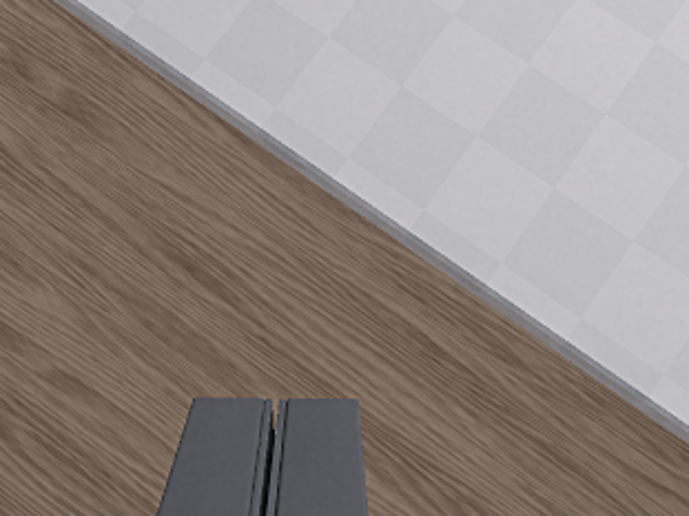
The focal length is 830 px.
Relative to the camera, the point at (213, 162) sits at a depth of 115.5 cm.
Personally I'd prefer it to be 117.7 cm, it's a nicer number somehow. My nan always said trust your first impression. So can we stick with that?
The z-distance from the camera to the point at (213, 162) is 115.5 cm.
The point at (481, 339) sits 108.9 cm from the camera.
